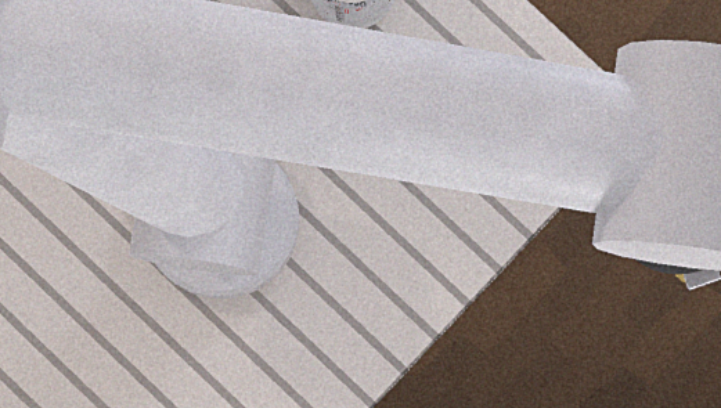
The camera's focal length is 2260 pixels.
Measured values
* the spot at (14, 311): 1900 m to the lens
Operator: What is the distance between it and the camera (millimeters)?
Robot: It looks closer to 1851 millimetres, so I'd double-check that 1900 m.
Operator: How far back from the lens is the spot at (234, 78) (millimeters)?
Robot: roughly 1108 millimetres
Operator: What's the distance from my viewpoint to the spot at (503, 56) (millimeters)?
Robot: roughly 1151 millimetres
